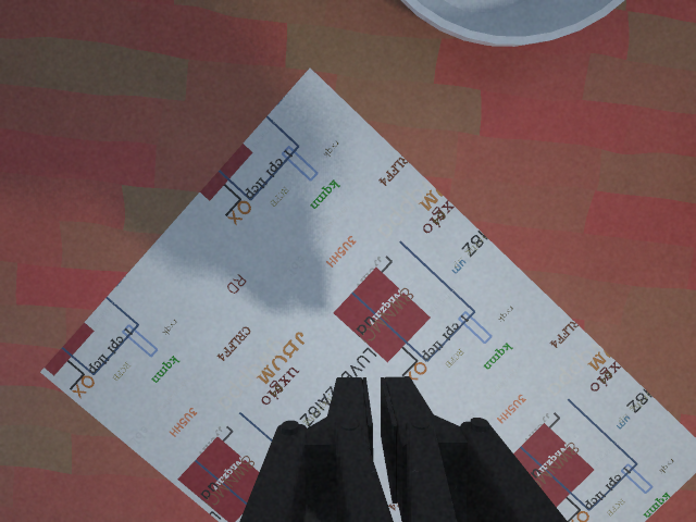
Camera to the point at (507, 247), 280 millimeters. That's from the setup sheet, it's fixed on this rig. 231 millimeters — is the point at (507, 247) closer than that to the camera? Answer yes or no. no
